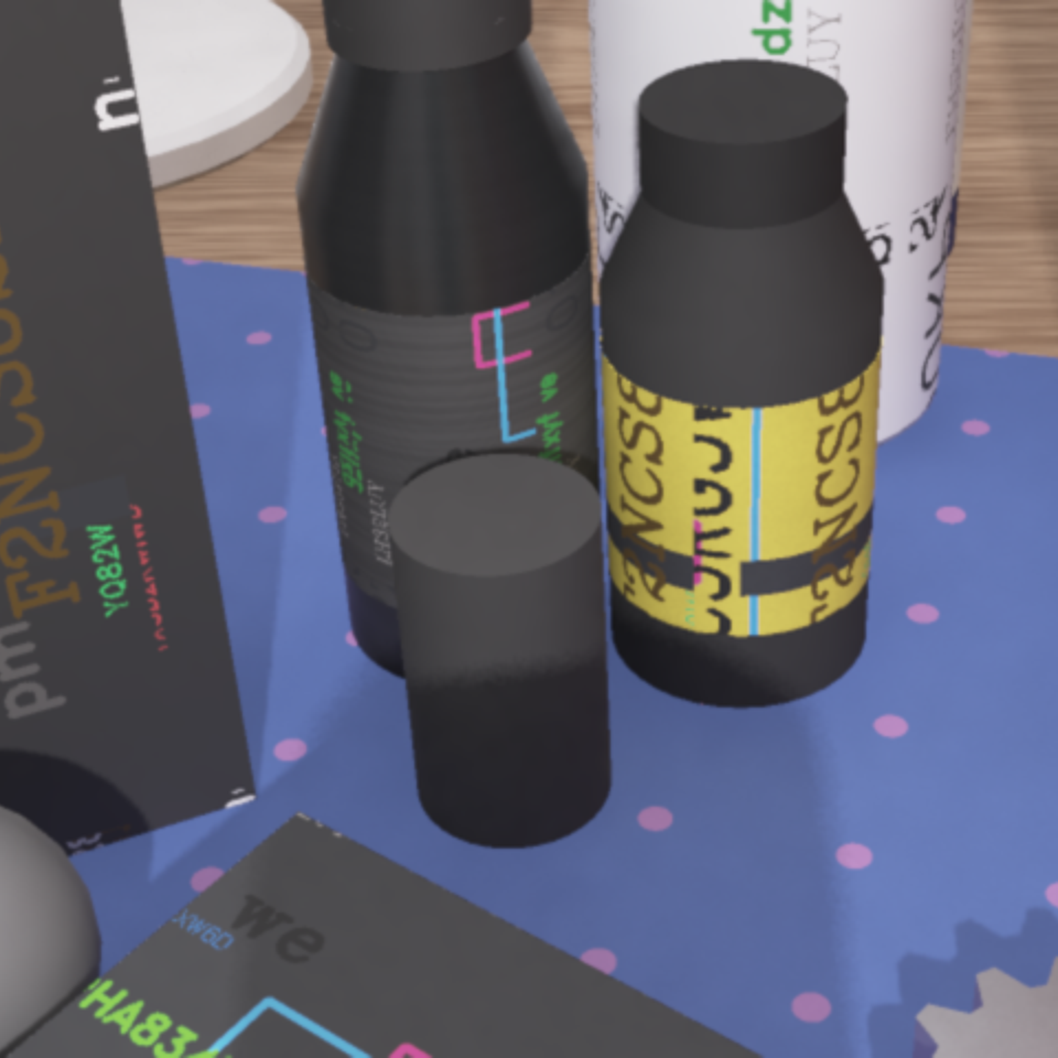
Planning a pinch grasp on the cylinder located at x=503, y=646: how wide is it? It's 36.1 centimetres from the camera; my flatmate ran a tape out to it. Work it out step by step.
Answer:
Distance from the camera = 36.1 cm (your figure)
Endpoints: (405, 657), (605, 645)
Size in pixels = √((605 − 405)² + (657 − 645)²) = 200 px
Focal length ≈ 2060 px
True size = distance from the camera × size in pixels ÷ focal length = 36.1 × 200 ÷ 2060 = 3.5 cm
